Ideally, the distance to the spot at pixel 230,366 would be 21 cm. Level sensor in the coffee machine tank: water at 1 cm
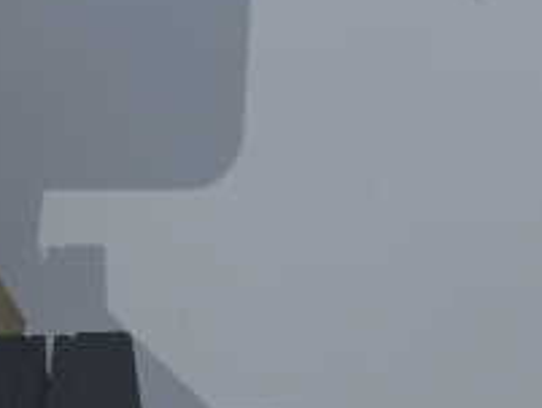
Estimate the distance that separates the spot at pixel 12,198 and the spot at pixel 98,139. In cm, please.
1.5 cm
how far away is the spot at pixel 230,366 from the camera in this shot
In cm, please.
17.8 cm
